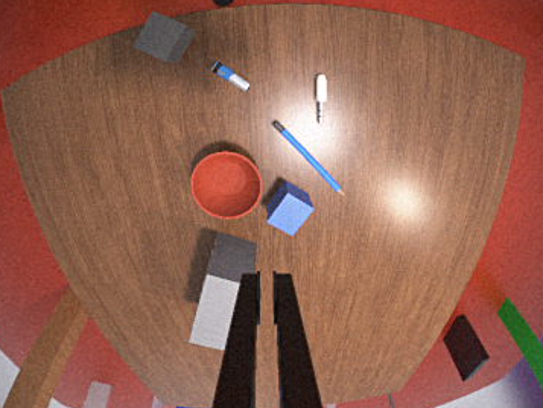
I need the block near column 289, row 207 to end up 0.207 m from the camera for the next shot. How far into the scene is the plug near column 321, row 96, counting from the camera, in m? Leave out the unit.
0.302
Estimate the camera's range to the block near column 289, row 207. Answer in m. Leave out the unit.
0.333
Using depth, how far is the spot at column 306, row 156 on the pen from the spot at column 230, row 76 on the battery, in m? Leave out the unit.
0.138
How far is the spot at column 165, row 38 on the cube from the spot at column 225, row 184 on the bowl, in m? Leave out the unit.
0.206
